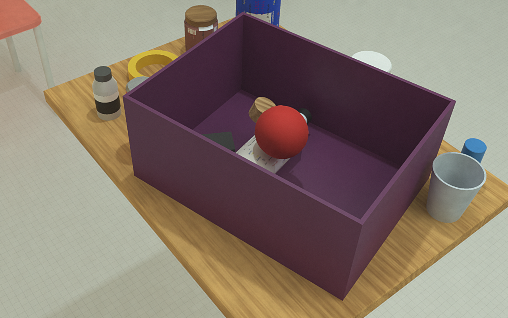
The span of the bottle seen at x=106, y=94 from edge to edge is 0.043 metres.
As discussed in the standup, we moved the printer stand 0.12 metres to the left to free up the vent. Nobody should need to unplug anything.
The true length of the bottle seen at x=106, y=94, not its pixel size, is 0.101 metres.
